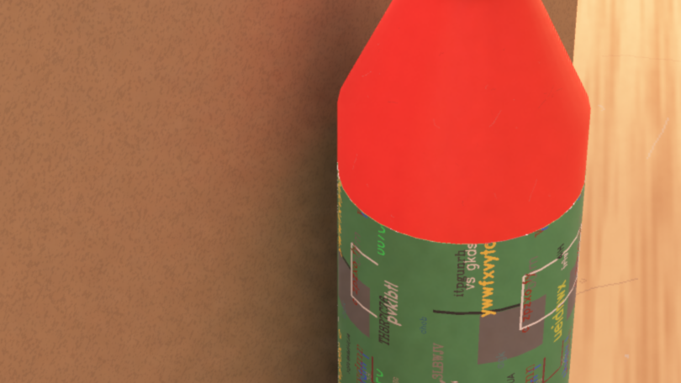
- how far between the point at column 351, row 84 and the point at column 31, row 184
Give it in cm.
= 10
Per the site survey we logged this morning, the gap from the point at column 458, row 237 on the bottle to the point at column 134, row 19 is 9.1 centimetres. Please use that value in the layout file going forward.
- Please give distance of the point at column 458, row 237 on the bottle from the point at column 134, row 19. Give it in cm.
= 9.1
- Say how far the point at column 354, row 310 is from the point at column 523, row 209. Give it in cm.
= 5.2
